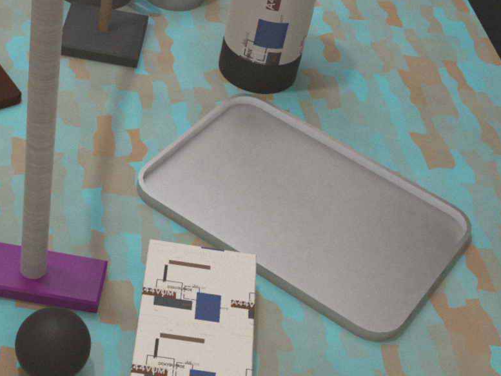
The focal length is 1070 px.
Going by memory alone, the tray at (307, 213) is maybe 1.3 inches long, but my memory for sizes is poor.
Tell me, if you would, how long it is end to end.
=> About 11.3 inches.
